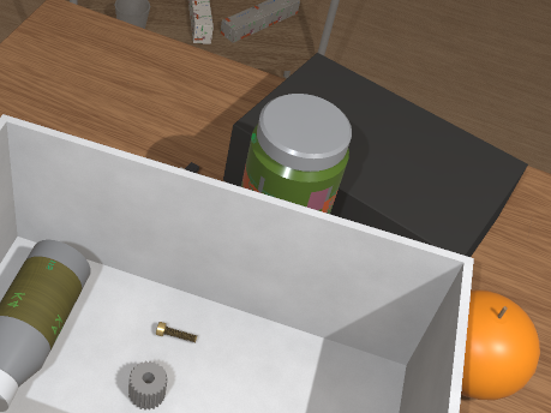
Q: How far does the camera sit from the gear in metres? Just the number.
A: 0.498
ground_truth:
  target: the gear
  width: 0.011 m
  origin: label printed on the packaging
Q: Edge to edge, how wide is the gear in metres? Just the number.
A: 0.011
